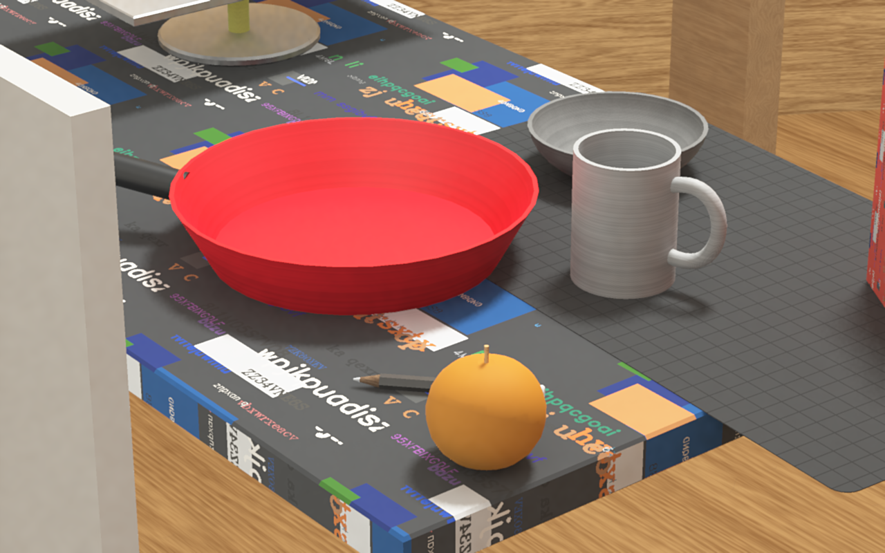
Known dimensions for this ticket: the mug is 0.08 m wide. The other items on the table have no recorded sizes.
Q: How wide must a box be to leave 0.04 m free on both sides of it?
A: 0.16 m
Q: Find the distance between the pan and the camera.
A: 1.37 m
